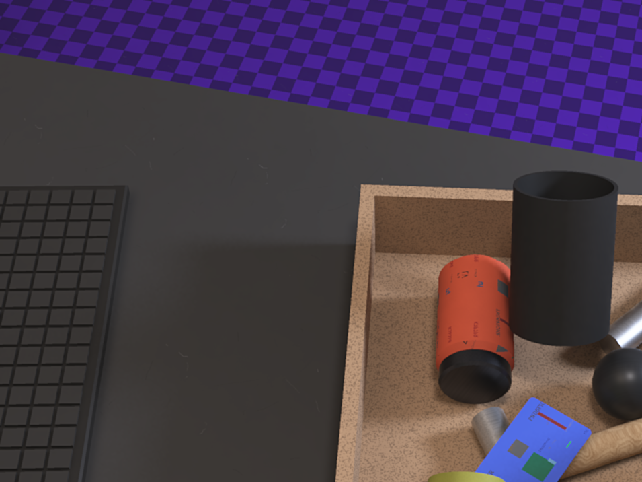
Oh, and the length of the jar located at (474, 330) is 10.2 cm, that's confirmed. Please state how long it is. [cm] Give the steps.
Real size ≈ 10.2 cm, as given
So the length is 10.2 cm.
